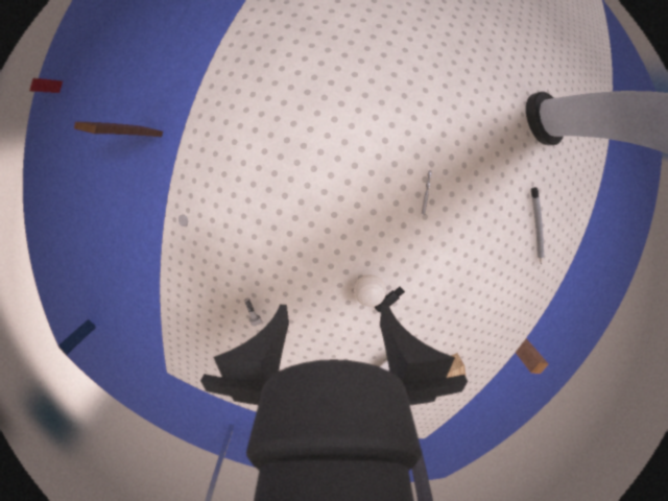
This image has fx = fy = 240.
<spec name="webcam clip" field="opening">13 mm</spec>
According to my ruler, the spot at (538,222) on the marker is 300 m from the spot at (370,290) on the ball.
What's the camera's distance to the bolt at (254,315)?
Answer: It's about 334 mm away.
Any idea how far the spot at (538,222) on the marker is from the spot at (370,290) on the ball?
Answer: About 303 mm, going by the photo. Is 300 m a typo?
